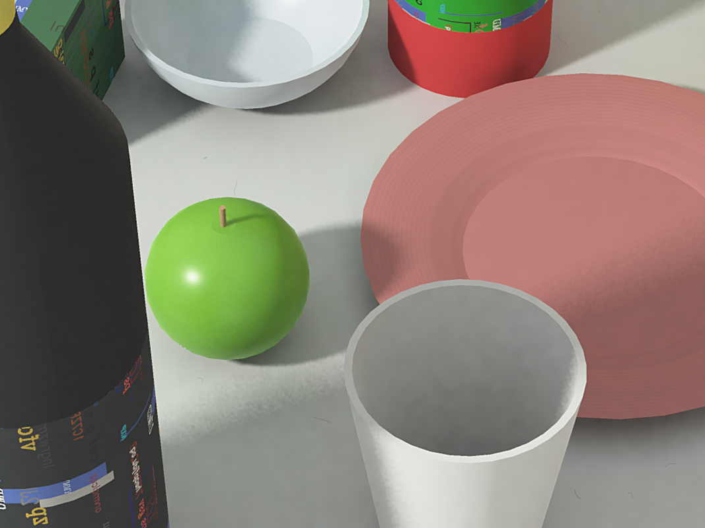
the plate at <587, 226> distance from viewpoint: 42.5 inches
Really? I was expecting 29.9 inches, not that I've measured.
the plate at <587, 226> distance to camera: 42.5 inches
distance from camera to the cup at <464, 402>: 38.3 inches
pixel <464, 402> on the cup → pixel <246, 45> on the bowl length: 10.4 inches
